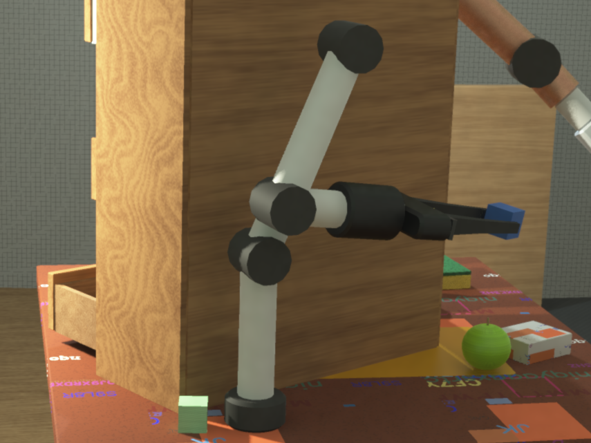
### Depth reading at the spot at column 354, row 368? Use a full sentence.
The distance from the camera to the spot at column 354, row 368 is 1.79 meters.

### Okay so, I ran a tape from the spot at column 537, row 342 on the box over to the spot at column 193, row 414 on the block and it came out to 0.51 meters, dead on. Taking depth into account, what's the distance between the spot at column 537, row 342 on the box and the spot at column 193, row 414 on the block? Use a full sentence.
The vector from the spot at column 537, row 342 on the box to the spot at column 193, row 414 on the block has a length of 0.51 meters.

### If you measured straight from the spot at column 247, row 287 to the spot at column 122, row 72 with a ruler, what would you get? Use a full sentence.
The 3D distance between the spot at column 247, row 287 and the spot at column 122, row 72 comes to 0.29 meters.

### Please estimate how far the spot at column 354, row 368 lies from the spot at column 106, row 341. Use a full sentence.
Going straight from the spot at column 354, row 368 to the spot at column 106, row 341 covers 0.31 meters.

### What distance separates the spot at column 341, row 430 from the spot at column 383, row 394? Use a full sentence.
The vector from the spot at column 341, row 430 to the spot at column 383, row 394 has a length of 0.13 meters.

